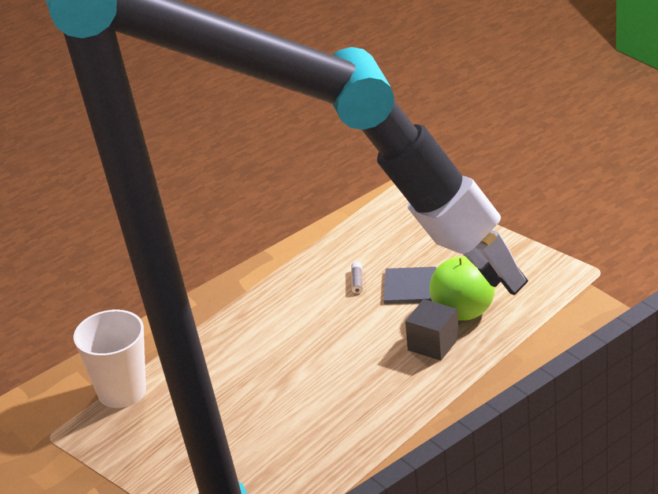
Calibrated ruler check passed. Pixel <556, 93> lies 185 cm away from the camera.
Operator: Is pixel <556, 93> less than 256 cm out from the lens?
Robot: Yes.
